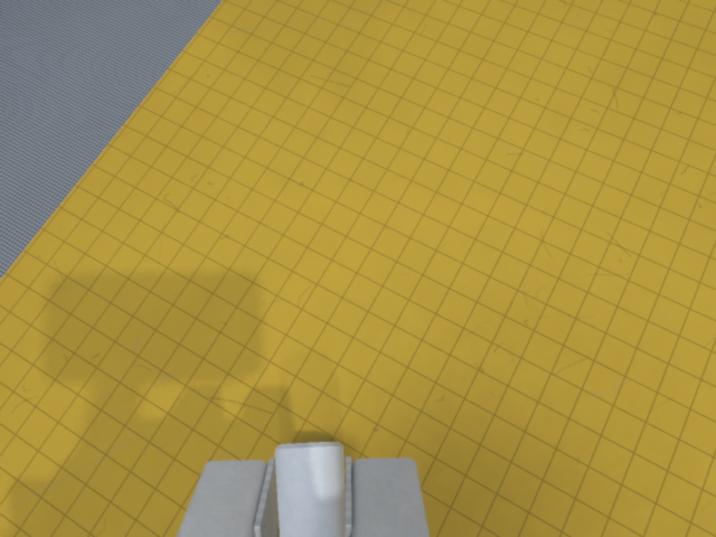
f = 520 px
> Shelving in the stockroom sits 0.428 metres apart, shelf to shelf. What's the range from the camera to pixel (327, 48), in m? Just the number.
0.261
